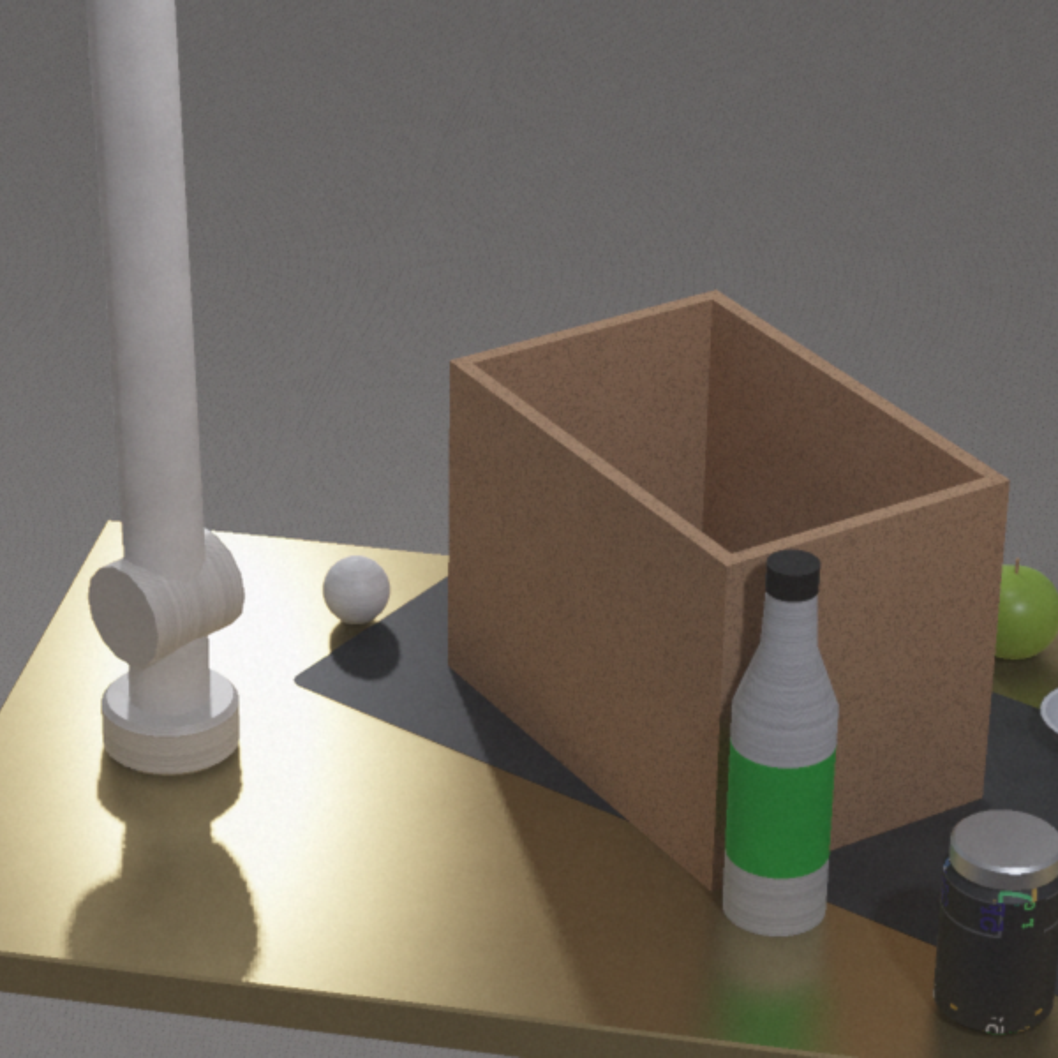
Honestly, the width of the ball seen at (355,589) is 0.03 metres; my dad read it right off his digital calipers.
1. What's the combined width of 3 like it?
0.09 metres
